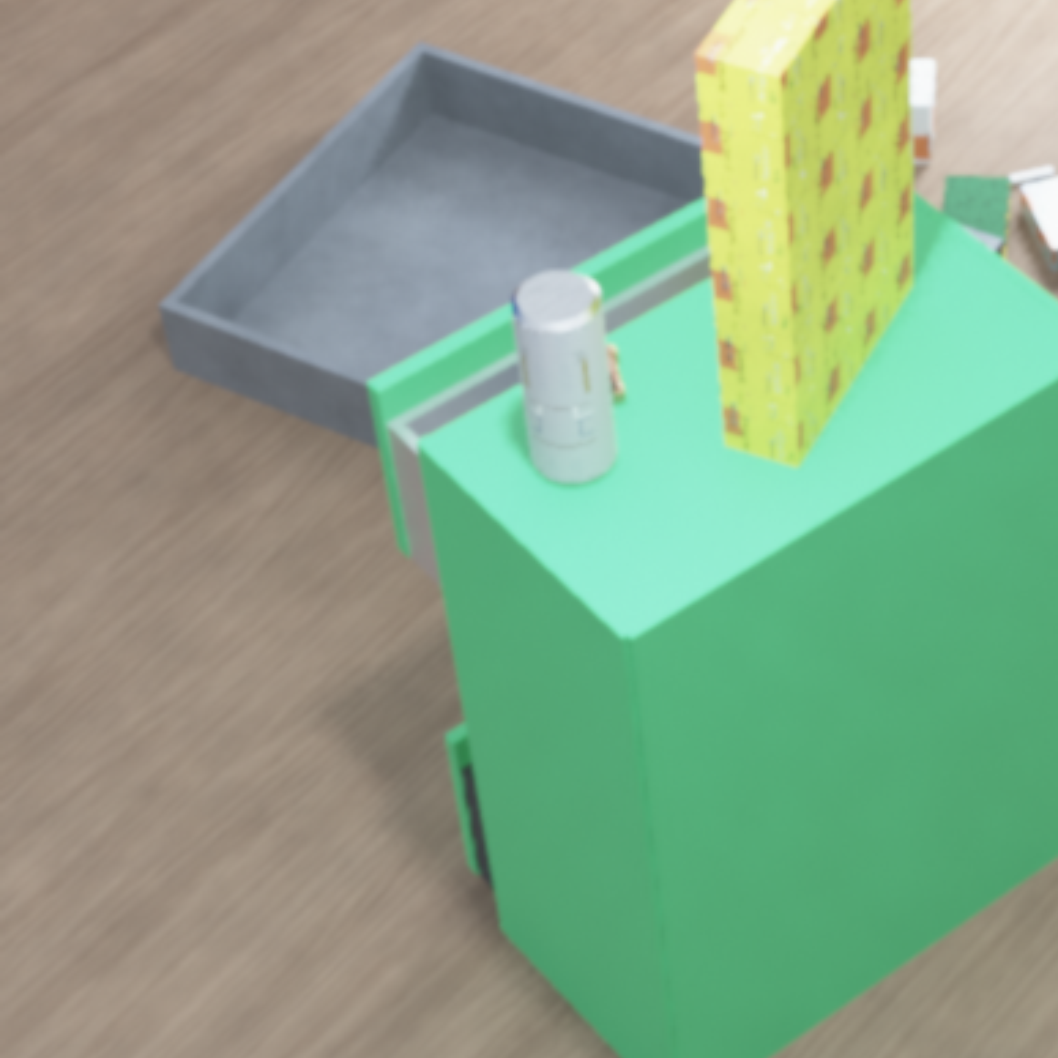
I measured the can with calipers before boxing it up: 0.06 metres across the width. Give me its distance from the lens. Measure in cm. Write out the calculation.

Physical size ≈ 6.0 cm, as given
Endpoints: (522, 382), (609, 372)
Size in the image = sqrt((609 - 522)^2 + (382 - 372)^2) = 88 px
Focal length ≈ 3190 px
Distance = focal length * physical size / size in the image = 3190 * 6.0 / 88 = 217.5 cm
